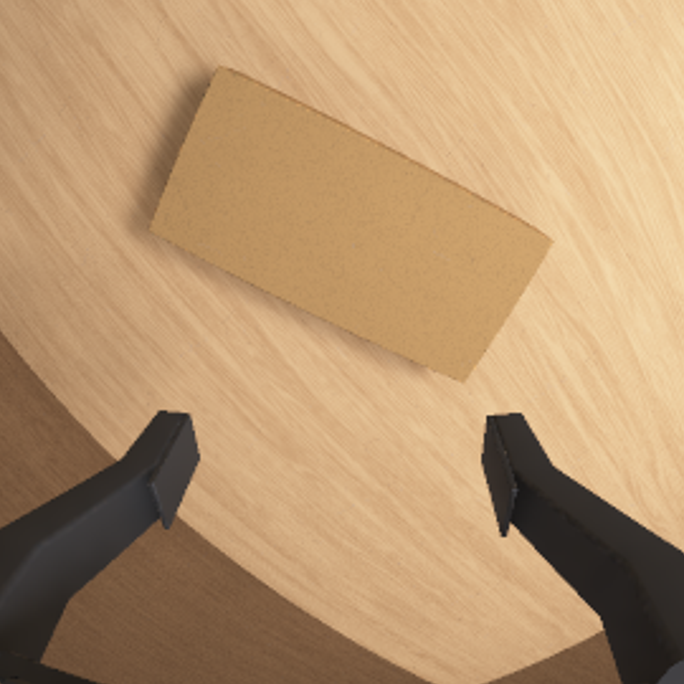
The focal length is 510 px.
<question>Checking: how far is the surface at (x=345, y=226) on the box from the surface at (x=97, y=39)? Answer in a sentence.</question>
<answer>I'd say 197mm.</answer>
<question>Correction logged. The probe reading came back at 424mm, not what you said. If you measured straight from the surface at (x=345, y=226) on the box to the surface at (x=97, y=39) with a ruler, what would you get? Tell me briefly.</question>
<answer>424mm</answer>
